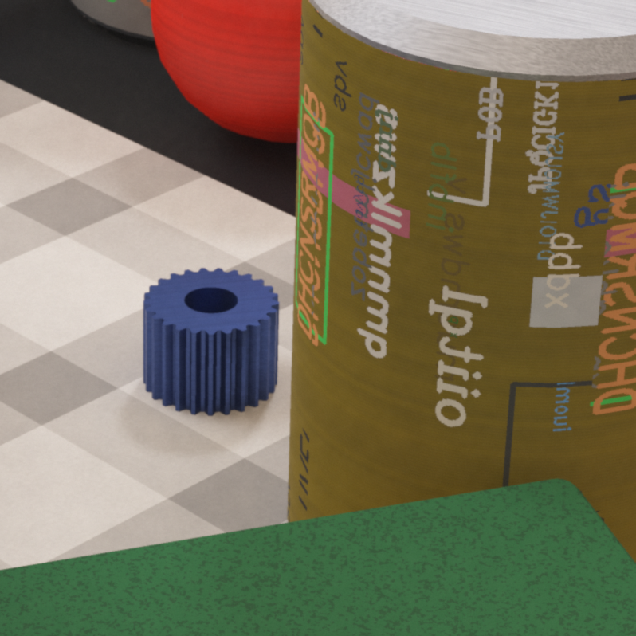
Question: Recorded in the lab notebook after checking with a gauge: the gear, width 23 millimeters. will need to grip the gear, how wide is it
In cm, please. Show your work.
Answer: Actual size ≈ 2.3 cm (your figure)
So the width is 2.3 cm.
